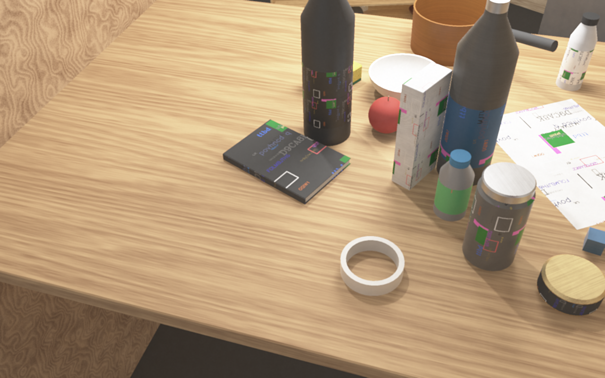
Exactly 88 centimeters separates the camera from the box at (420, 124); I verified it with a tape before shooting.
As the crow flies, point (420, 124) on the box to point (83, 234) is 54.8 centimeters.
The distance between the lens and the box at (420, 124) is 88 centimeters.
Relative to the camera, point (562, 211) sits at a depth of 92.5 centimeters.
